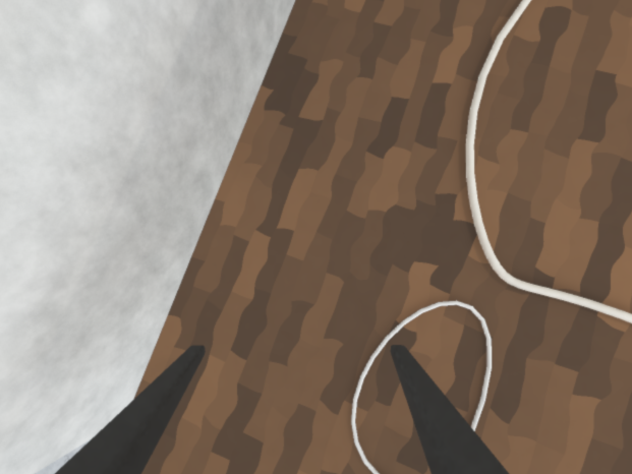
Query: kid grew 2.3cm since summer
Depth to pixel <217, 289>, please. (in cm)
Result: 27cm.
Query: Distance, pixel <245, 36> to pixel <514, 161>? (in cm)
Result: 68cm.
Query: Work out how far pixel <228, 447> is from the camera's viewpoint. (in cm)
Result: 25cm.
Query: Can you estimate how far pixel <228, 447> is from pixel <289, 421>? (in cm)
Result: 6cm.
